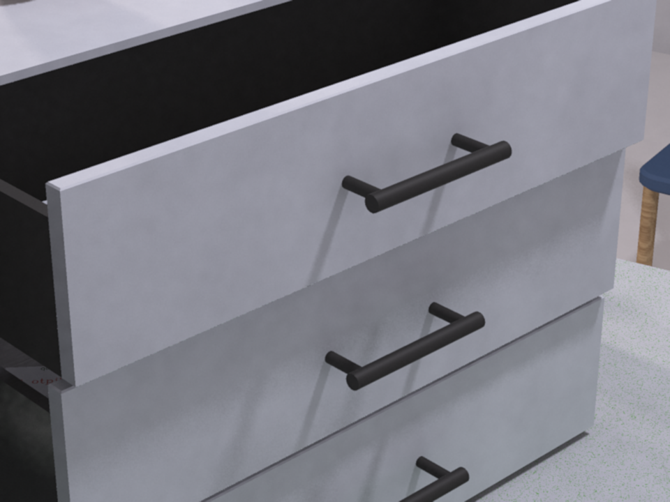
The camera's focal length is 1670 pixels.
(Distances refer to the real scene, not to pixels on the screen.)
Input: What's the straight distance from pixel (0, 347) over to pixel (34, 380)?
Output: roughly 5 centimetres
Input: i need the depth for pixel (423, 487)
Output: roughly 112.2 centimetres
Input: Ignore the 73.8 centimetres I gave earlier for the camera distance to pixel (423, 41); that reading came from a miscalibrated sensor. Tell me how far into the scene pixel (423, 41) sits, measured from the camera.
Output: roughly 121.7 centimetres
